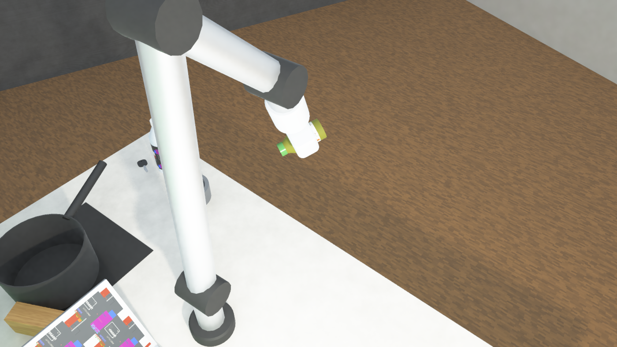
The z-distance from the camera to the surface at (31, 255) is 115.9 centimeters.
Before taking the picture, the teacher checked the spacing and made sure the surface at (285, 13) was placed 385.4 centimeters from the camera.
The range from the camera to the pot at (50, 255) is 116.7 centimeters.
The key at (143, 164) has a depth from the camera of 140.2 centimeters.
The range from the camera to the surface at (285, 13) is 385.4 centimeters.
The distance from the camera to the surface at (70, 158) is 265.4 centimeters.
